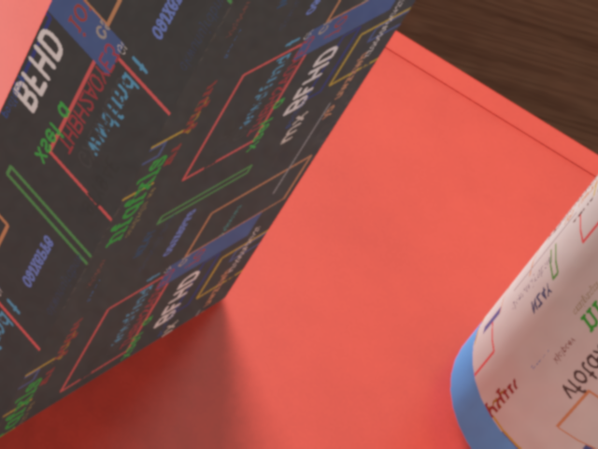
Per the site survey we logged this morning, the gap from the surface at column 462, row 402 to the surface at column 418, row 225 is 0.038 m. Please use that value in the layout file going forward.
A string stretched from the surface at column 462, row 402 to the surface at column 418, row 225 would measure 0.038 m.
